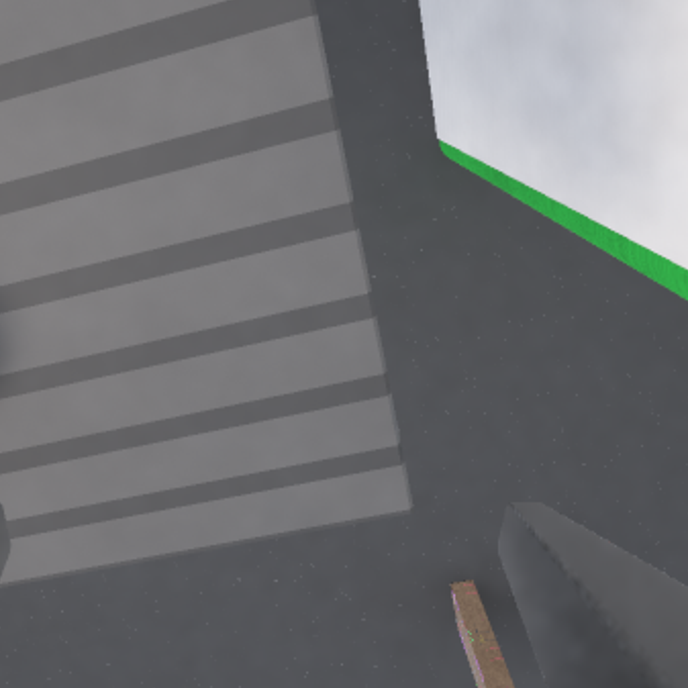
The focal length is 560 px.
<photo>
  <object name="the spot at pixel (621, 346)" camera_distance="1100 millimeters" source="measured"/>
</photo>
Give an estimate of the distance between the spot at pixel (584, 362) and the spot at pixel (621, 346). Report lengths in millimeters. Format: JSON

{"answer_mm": 68}

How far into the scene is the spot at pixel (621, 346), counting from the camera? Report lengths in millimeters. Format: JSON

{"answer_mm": 1100}

